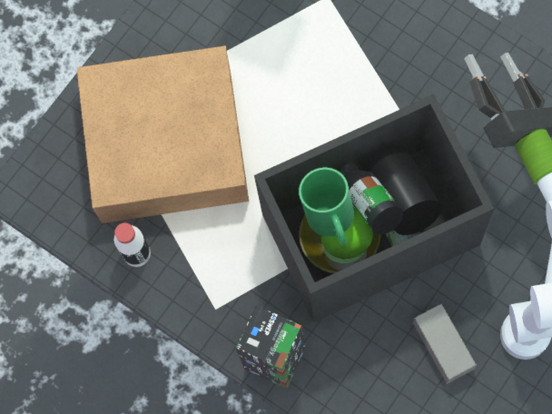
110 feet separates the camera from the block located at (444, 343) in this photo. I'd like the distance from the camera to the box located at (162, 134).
7.5 feet.

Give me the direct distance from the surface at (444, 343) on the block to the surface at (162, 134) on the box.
About 1.8 feet, straight-line.

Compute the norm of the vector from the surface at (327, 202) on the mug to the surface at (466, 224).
Approximately 0.7 feet.

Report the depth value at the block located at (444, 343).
It looks closer to 7.3 feet, so I'd double-check that 110 feet.

